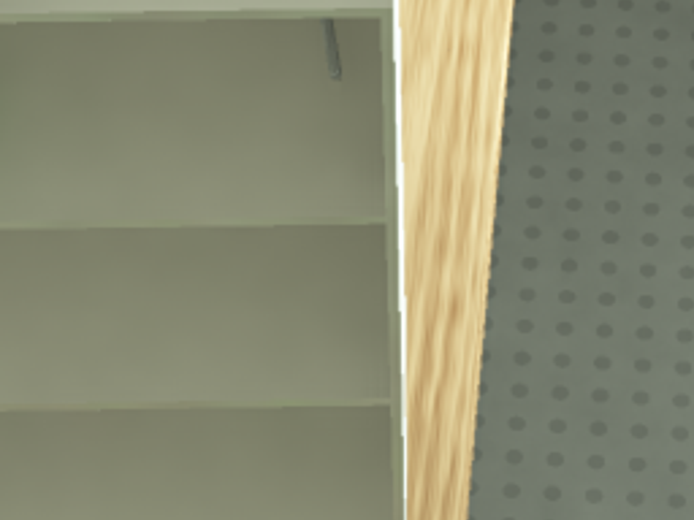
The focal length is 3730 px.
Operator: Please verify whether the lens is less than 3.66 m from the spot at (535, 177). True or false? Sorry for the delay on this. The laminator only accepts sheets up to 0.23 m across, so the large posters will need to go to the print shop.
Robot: true
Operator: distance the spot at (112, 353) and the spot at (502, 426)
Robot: 1.22 m
